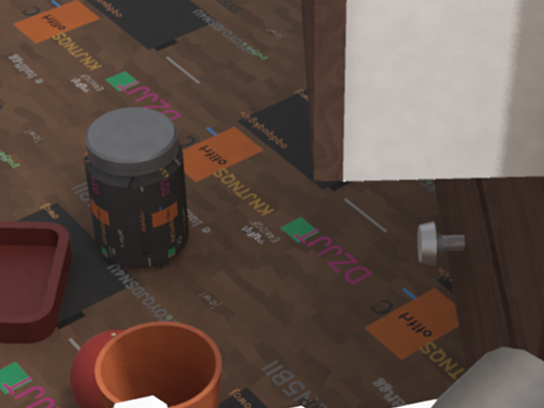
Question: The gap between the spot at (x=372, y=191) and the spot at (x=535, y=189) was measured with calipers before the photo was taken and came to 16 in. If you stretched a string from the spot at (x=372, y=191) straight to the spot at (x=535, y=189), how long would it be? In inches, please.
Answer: 16

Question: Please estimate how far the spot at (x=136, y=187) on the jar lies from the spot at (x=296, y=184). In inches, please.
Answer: 6.4

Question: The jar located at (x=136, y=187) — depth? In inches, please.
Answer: 37

